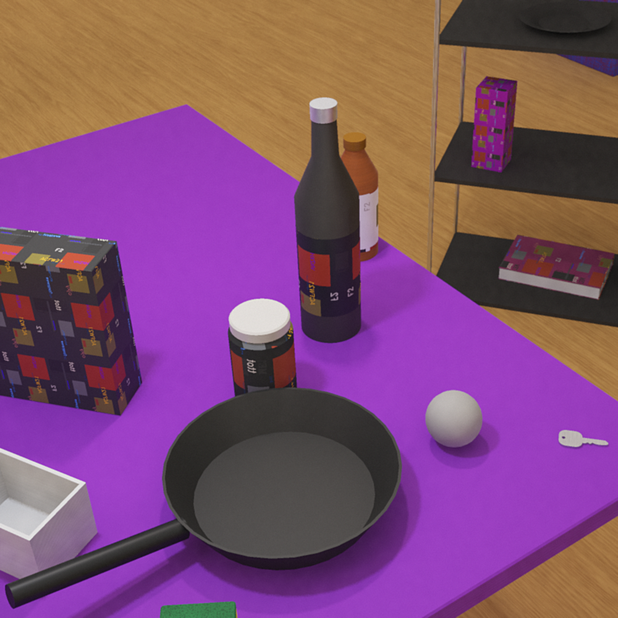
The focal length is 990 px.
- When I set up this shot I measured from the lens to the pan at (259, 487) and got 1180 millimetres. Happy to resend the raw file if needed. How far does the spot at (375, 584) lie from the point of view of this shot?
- 1063 millimetres
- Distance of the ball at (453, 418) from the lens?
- 1185 millimetres
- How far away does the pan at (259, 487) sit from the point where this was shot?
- 1180 millimetres
